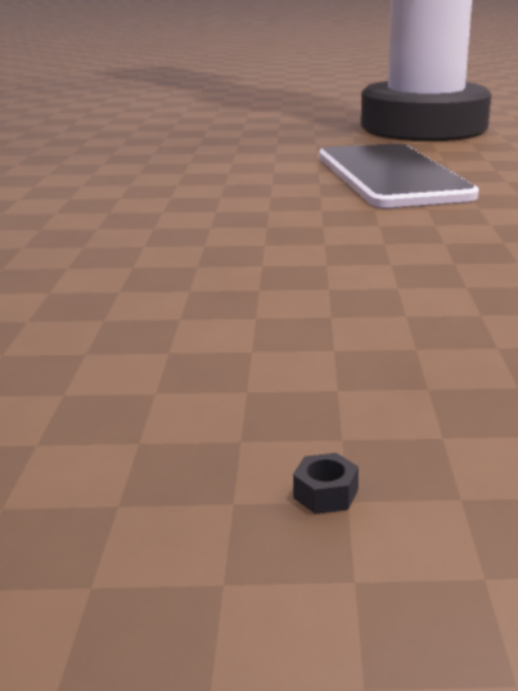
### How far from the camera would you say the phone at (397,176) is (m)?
0.502m

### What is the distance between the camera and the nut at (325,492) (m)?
0.204m

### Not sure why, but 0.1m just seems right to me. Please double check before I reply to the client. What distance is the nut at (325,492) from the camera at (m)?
0.204m

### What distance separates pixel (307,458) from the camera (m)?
0.217m

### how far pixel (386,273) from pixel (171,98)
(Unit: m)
0.57m

